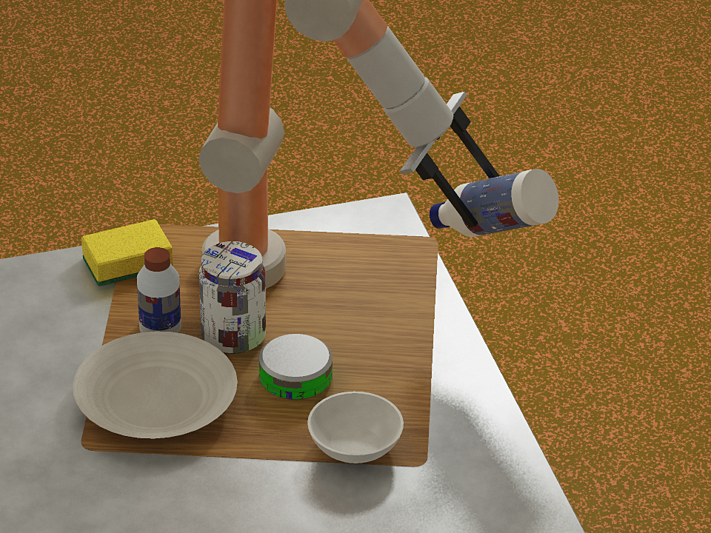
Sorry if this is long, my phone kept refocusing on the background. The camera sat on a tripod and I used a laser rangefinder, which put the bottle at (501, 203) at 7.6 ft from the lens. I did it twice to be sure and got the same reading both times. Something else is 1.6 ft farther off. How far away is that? That would be 9.2 ft.
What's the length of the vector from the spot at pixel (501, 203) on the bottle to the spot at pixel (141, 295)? I get 1.2 ft.
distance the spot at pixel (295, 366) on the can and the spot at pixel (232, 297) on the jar Straight line: 0.3 ft.
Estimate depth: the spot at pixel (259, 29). That's 7.5 ft.
